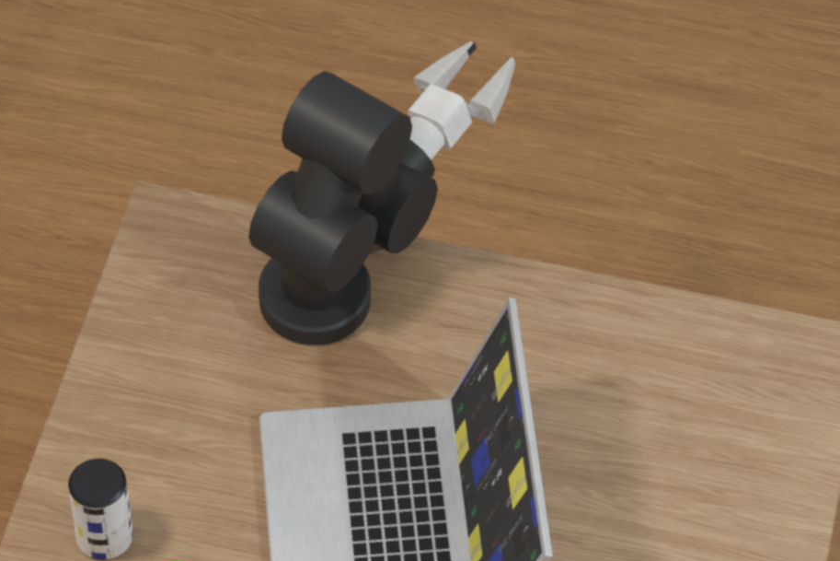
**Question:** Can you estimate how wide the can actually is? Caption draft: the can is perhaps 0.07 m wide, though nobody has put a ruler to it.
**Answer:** approx. 0.06 m

